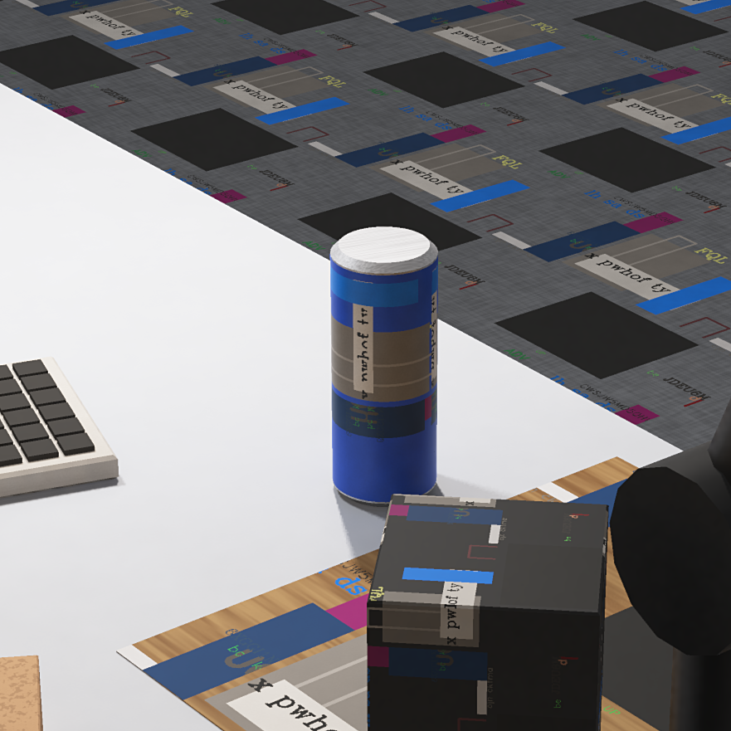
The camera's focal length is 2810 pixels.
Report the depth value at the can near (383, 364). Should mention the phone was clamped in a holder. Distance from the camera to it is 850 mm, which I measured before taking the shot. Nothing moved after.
850 mm
